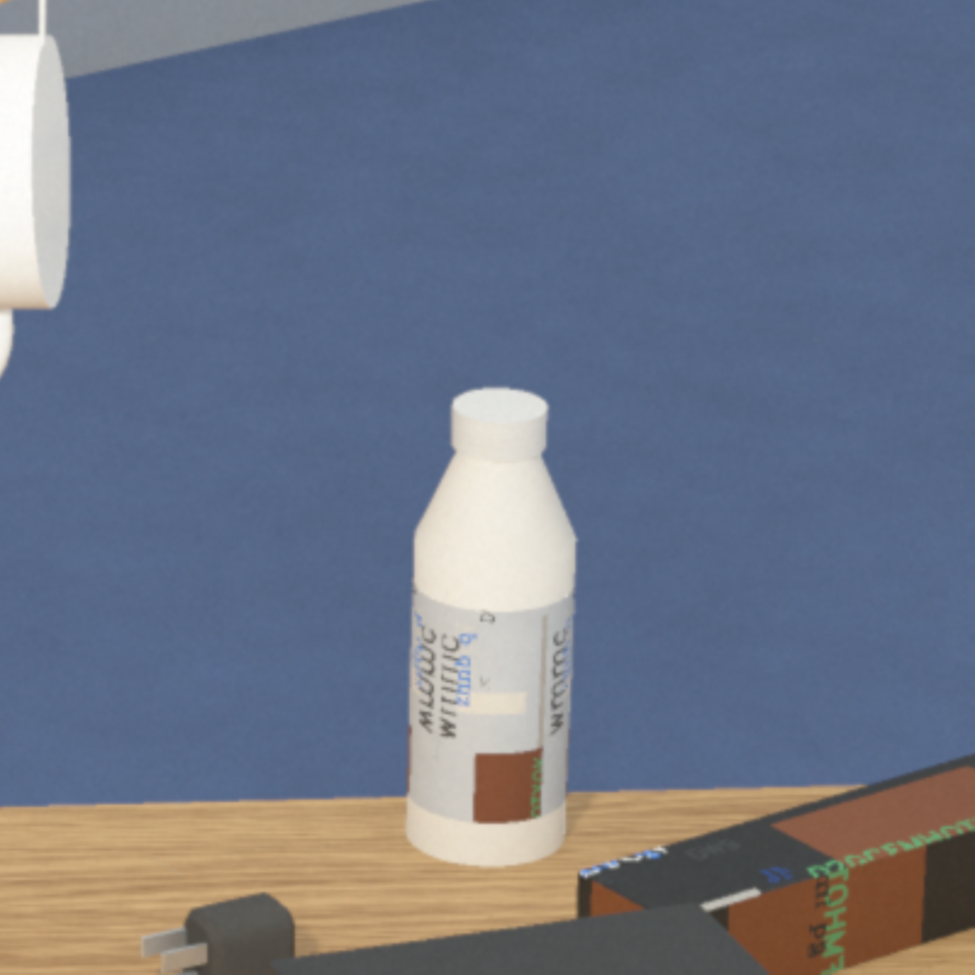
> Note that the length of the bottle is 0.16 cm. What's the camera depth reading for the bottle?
2.8 m
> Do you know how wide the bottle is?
0.05 m
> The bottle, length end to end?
It looks closer to 0.16 m, so I'd double-check that 0.16 cm.
